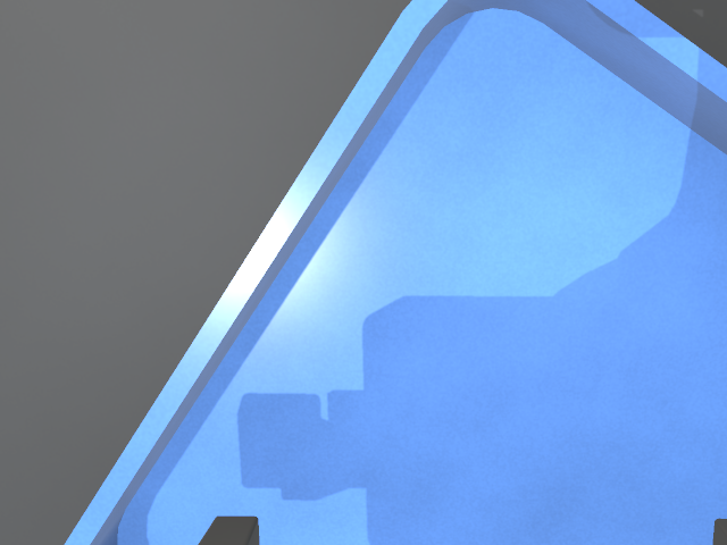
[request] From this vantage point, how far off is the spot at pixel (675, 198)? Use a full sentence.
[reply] The range from the camera to the spot at pixel (675, 198) is 14.9 cm.
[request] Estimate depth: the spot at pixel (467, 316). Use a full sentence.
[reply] The camera sees the spot at pixel (467, 316) at a depth of 15.8 cm.
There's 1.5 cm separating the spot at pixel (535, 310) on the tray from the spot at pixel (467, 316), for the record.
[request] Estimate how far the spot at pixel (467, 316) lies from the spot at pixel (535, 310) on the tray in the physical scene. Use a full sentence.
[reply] A string stretched from the spot at pixel (535, 310) on the tray to the spot at pixel (467, 316) would measure 1.5 cm.
